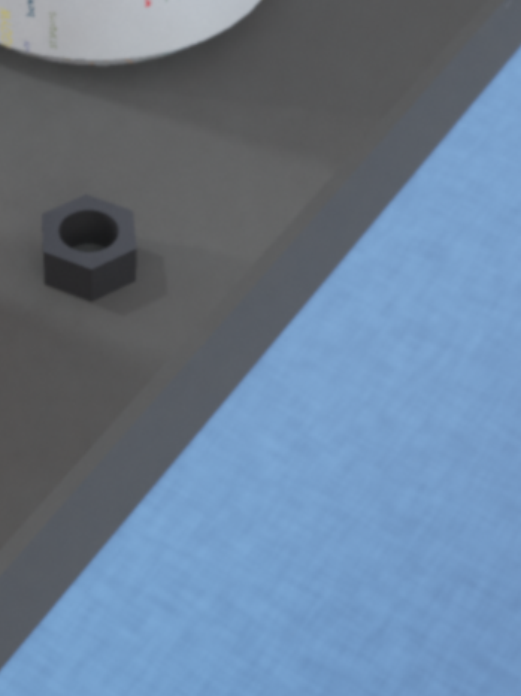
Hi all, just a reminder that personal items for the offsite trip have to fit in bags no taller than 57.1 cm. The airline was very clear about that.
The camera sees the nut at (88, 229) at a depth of 27.1 cm.
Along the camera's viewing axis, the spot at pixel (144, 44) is 29.8 cm out.
